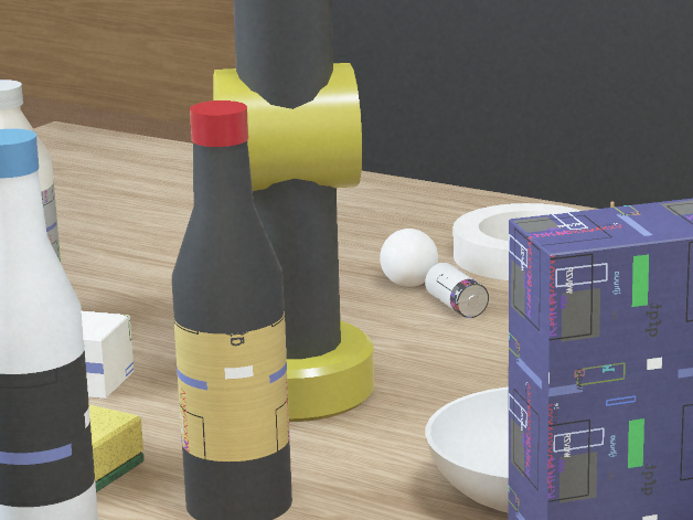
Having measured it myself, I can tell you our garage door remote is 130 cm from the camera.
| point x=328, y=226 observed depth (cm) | 120.2 |
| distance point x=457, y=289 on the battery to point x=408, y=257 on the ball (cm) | 6 |
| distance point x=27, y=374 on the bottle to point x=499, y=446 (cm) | 29.4 |
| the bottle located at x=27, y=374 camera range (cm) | 100 |
